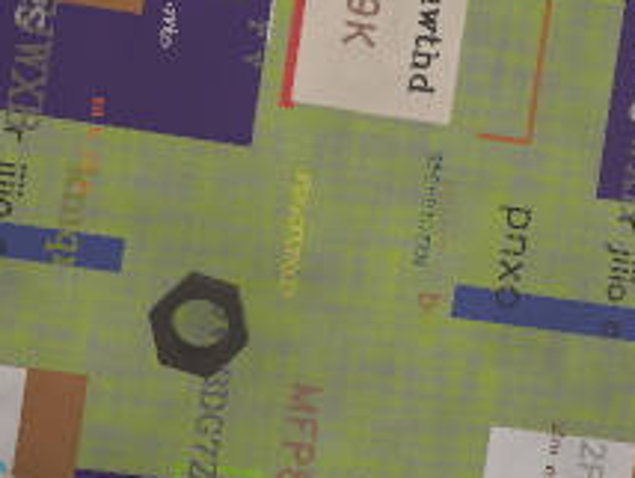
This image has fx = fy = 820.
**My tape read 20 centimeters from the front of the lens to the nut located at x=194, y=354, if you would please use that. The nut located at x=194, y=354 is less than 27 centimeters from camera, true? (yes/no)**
yes

